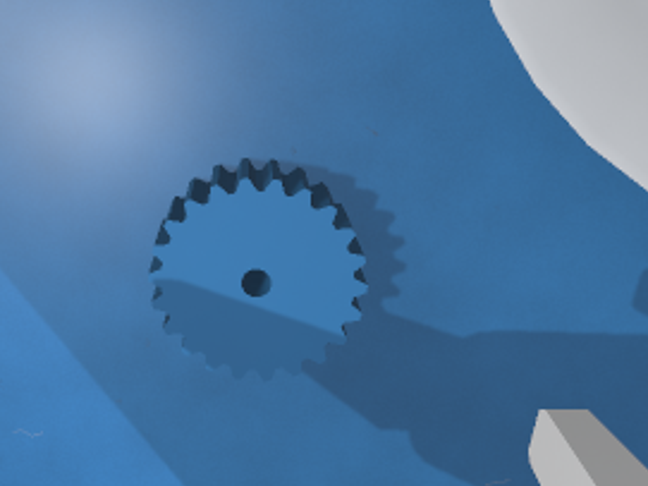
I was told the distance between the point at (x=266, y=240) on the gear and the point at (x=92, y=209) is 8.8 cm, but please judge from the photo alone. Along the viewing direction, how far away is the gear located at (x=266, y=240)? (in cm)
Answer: 17.2
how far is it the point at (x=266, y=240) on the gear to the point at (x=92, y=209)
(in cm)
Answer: 5
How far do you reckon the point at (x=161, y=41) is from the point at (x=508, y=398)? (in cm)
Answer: 13.4
